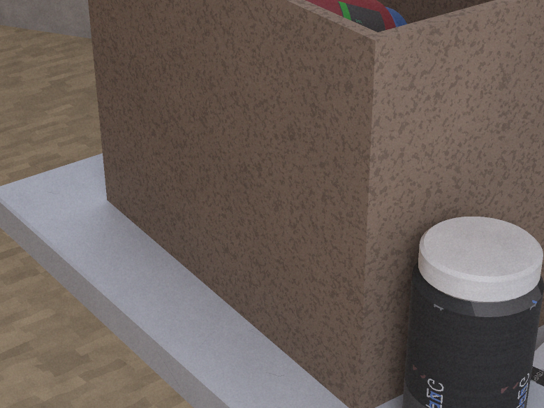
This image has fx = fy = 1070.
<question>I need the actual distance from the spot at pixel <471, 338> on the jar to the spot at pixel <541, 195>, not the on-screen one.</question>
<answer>130 millimetres</answer>
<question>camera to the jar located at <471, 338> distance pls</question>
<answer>516 millimetres</answer>
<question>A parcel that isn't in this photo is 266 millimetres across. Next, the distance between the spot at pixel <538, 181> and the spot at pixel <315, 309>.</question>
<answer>143 millimetres</answer>
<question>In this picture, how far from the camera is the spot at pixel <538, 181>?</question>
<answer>603 millimetres</answer>
